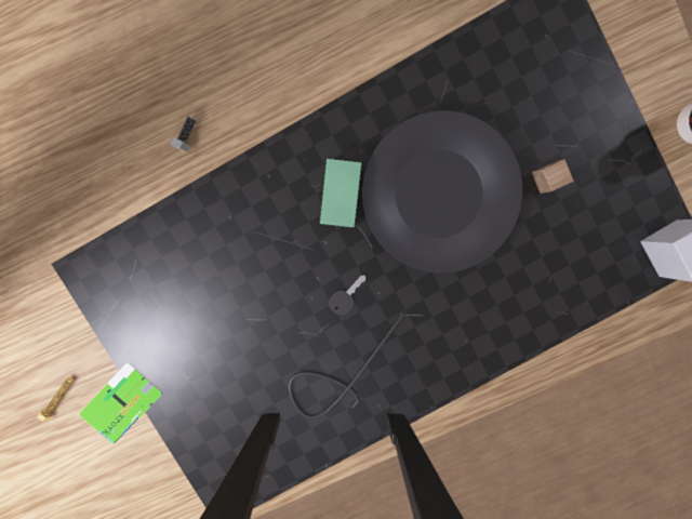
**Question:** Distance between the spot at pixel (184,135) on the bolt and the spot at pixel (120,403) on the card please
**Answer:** Roughly 315 millimeters.

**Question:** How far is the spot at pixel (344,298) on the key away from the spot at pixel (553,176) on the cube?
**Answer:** About 257 millimeters, straight-line.

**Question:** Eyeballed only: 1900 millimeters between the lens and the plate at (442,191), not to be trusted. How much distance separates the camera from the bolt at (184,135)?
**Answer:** The depth is 425 millimeters.

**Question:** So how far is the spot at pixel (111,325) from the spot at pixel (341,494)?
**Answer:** About 929 millimeters apart.

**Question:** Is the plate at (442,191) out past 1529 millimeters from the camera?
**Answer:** No

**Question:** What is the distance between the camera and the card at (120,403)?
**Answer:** Close to 462 millimeters.

